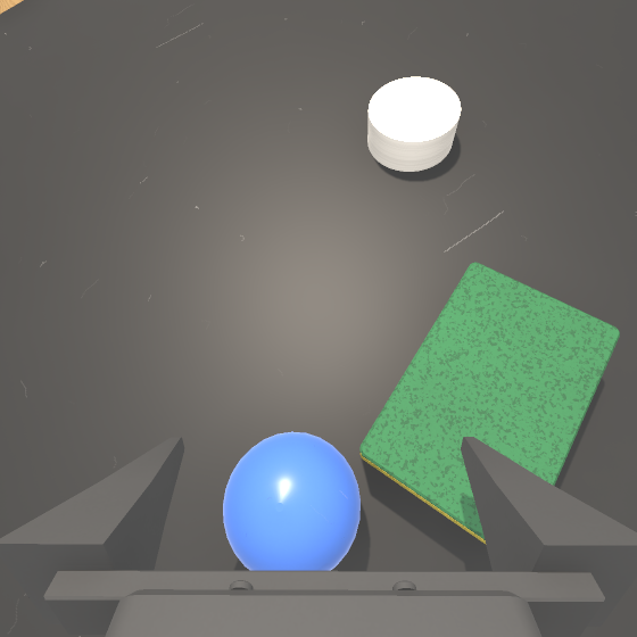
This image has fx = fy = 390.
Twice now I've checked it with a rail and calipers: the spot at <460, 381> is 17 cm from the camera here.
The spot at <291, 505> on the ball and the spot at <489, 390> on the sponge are 10 cm apart.
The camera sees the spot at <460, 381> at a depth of 17 cm.
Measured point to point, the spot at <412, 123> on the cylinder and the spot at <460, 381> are 17 cm apart.
